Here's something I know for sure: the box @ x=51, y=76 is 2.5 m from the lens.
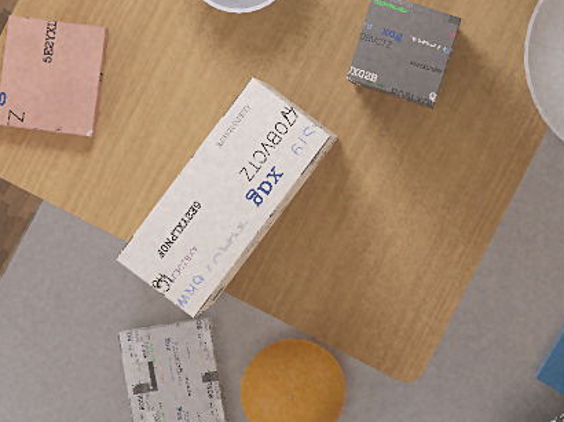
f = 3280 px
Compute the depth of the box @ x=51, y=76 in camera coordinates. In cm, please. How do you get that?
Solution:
Distance = 250.0 cm (given)
So the depth is 250.0 cm.
